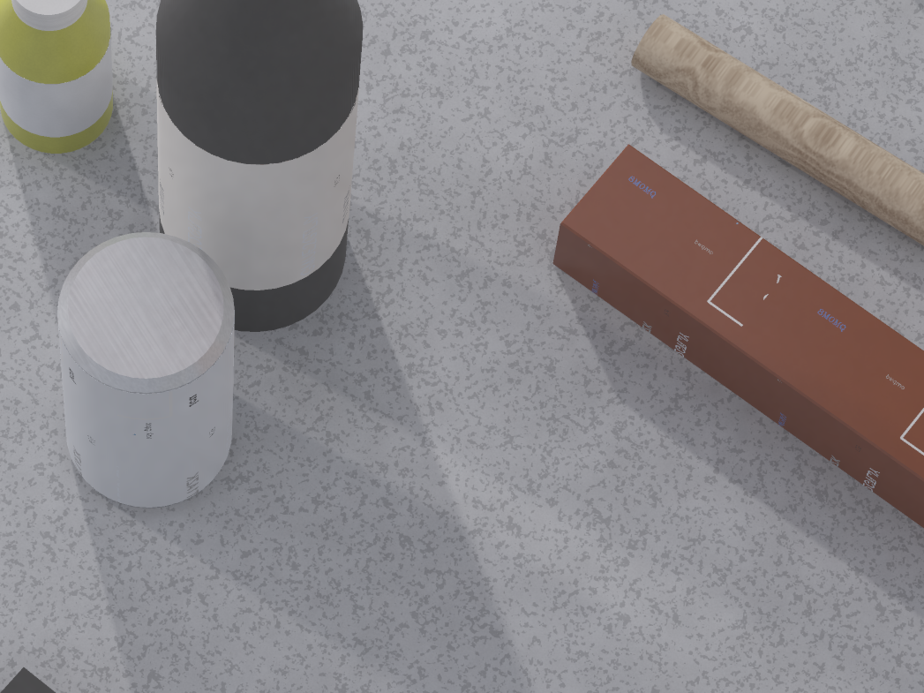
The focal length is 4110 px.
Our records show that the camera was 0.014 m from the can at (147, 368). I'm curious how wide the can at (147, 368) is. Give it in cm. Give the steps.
0.014 m can't be right, so I'll go by the picture.
Depth ≈ 154.4 cm
Edges: (62, 370), (233, 370)
Size in the image = 233 − 62 = 171 px
Actual size = depth × size in the image ÷ focal length = 154.4 × 171 ÷ 4110 = 6.4 cm
